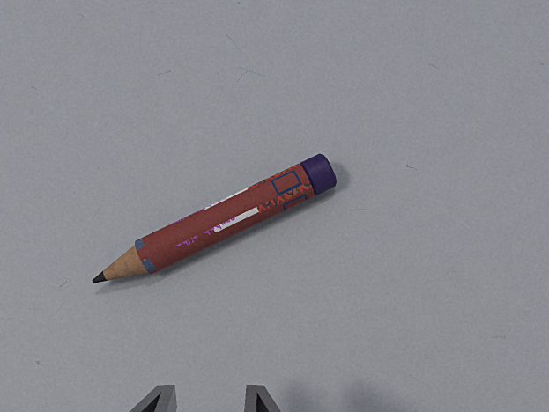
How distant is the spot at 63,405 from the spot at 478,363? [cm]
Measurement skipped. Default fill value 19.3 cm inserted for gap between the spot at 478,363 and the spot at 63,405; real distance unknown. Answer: 14.5
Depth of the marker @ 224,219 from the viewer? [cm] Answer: 18.6
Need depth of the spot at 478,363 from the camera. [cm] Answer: 15.9
